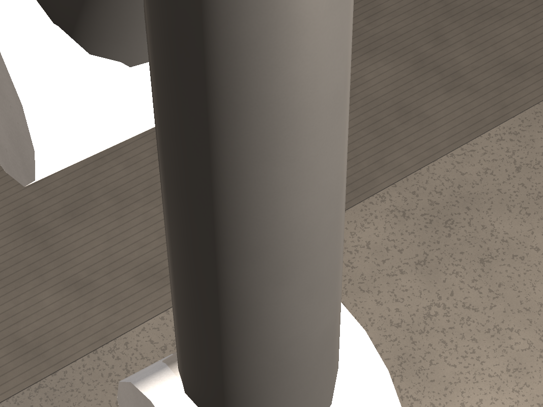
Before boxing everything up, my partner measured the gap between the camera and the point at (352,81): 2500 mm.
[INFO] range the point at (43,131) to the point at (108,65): 34 mm
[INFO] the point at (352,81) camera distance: 2500 mm
